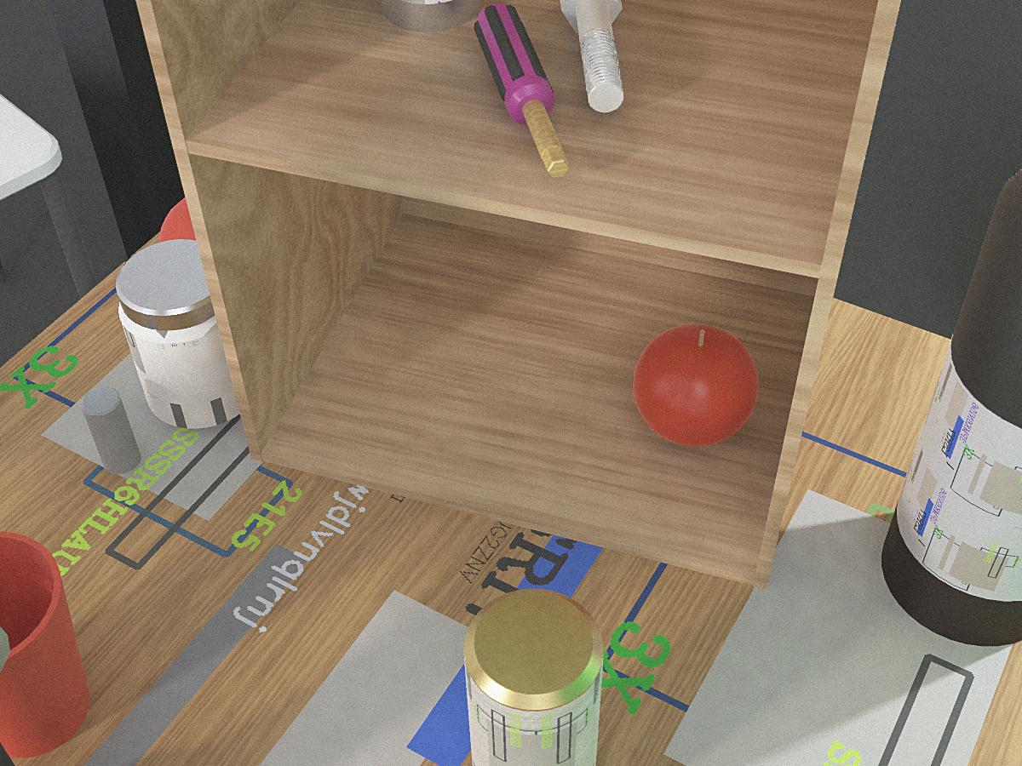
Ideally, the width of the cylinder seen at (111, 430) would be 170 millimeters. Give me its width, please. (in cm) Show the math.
Distance from the camera ≈ 69.7 cm
Edges: (93, 437), (129, 423)
Size in pixels = √((129 − 93)² + (437 − 423)²) = 39 px
Focal length ≈ 1290 px
Real size = distance from the camera × size in pixels ÷ focal length = 69.7 × 39 ÷ 1290 = 2.1 cm
